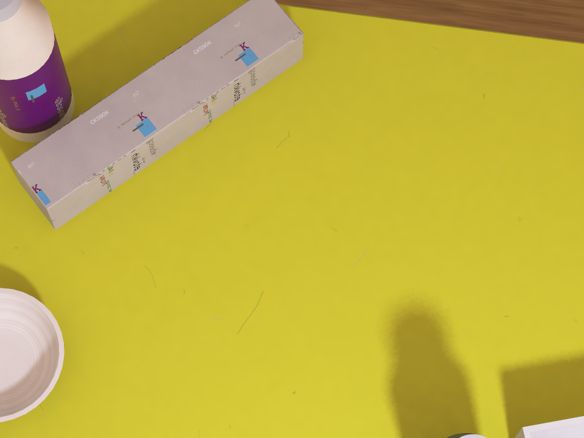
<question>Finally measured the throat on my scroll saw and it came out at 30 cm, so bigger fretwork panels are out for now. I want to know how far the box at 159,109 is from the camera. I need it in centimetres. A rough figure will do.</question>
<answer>93</answer>
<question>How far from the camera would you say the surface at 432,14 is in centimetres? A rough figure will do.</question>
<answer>200</answer>
